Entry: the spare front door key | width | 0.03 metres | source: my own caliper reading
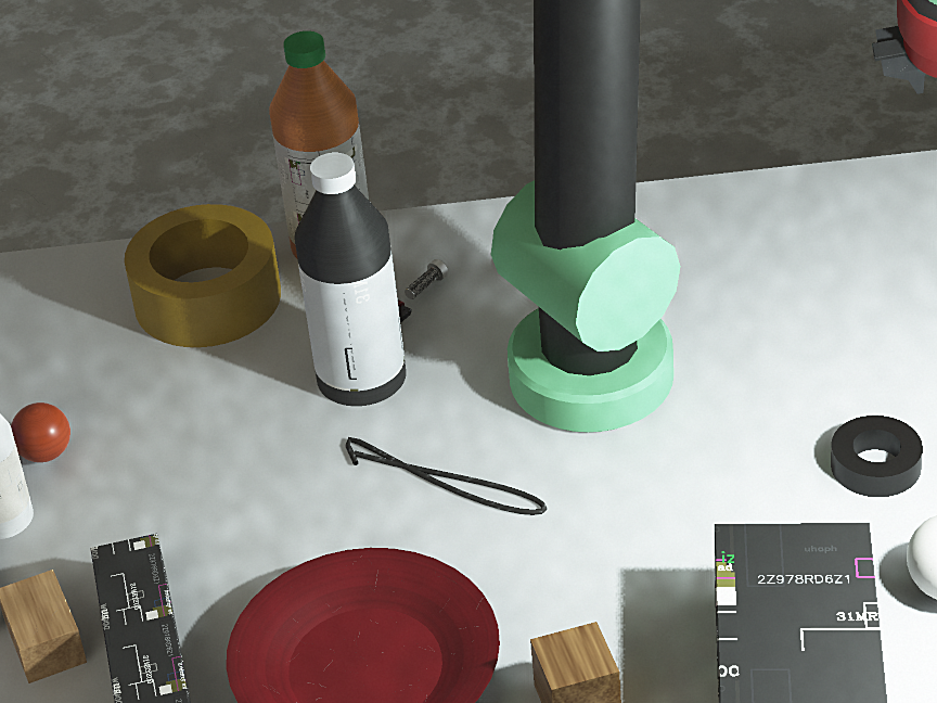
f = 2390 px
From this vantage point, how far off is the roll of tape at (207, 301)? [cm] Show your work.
Physical size: about 11.0 cm
Edges: (131, 290), (275, 261)
Size in the image = sqrt((275 - 131)^2 + (290 - 261)^2) = 147 px
Distance from the camera = focal length * physical size / size in the image = 2390 * 11.0 / 147 = 178.8 cm
